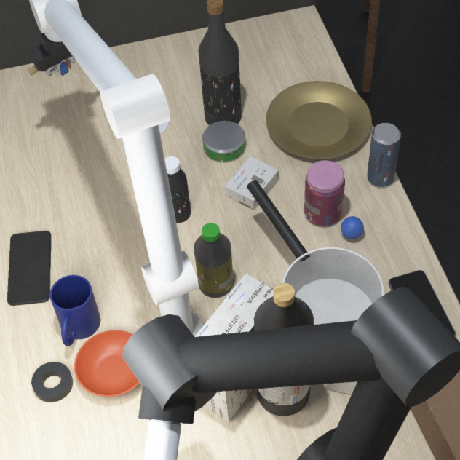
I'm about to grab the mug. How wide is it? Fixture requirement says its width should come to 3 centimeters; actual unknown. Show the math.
Distance from the camera ≈ 158.4 cm
Edges: (56, 314), (95, 303)
Size in the image = sqrt((95 - 56)^2 + (314 - 303)^2) = 41 px
Focal length ≈ 950 px
Actual size = distance from the camera * size in the image / focal length = 158.4 * 41 / 950 = 6.8 cm
